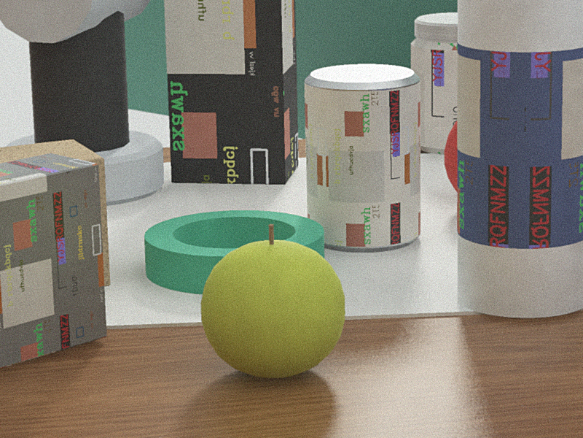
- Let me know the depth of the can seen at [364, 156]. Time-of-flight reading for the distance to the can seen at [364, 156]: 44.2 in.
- 44.2 in
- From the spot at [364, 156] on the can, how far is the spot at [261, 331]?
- 10.3 in
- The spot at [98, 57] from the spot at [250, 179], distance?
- 5.9 in
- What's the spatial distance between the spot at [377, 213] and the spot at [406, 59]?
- 179.6 in
